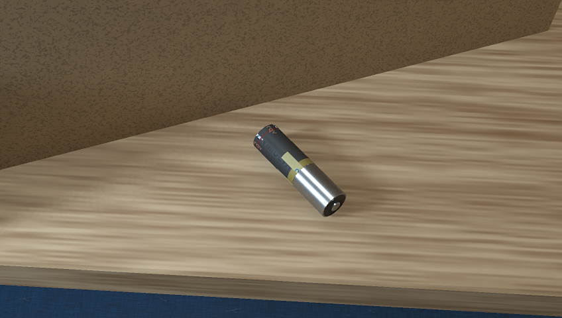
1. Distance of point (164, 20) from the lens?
Approximately 36.6 centimetres
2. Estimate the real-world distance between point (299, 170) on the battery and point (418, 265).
Approximately 8.5 centimetres
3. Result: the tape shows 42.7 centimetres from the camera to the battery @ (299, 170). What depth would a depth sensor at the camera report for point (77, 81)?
Approximately 41 centimetres
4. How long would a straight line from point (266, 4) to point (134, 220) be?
Approximately 15.6 centimetres
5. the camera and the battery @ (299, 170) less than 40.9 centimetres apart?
No
